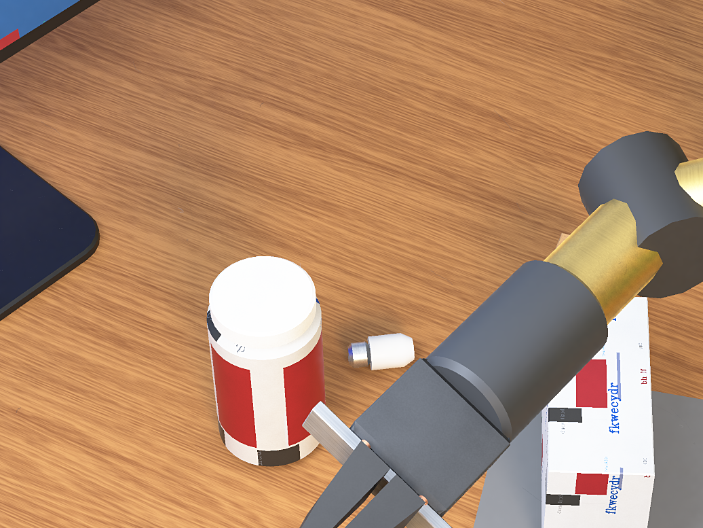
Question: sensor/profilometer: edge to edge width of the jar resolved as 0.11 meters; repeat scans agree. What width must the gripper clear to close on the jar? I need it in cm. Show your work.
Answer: Actual span = 11.0 cm, as given
No estimate is needed, so the answer is 11.0 cm.
